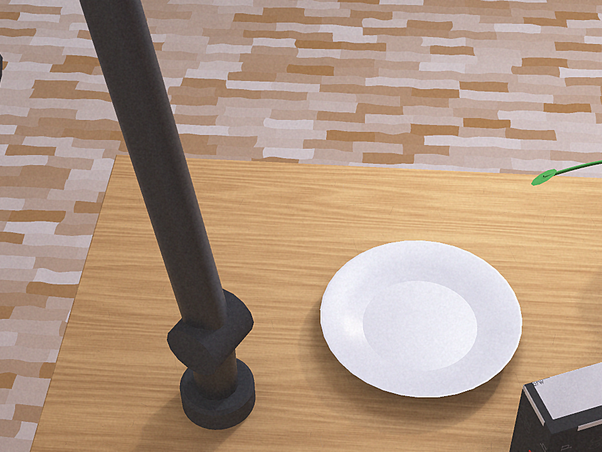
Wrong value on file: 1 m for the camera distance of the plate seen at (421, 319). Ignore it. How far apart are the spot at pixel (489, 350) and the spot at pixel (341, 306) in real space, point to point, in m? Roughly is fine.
0.2
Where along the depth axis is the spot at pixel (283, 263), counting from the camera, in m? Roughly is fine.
1.4
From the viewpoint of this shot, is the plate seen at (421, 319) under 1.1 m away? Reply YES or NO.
NO
